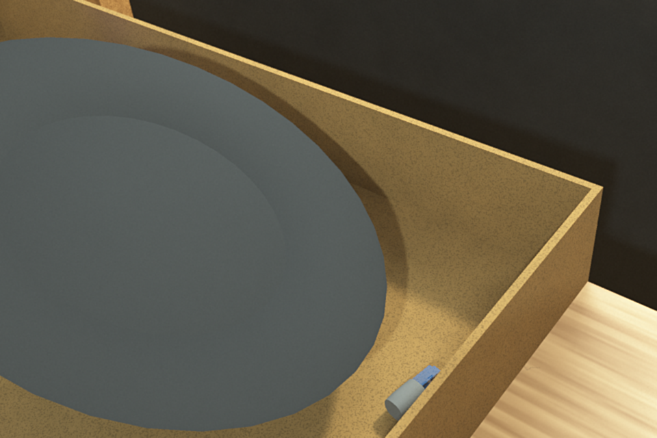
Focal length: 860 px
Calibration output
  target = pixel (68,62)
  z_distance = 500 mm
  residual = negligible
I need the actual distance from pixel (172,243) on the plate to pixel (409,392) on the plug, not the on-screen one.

I get 149 mm.

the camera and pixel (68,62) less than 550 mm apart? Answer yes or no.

yes

